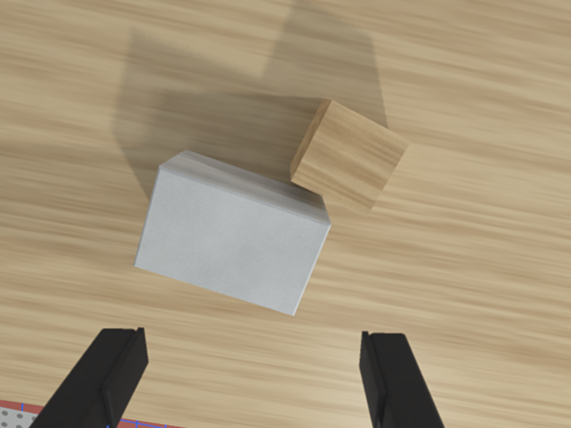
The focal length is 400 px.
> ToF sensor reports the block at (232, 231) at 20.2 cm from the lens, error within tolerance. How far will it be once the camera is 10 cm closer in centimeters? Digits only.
10.2
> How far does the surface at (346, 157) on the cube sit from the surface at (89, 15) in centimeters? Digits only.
16.6
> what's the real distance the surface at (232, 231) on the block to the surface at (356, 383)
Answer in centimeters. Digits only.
17.4
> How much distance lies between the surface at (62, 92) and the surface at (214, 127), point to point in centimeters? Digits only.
9.2
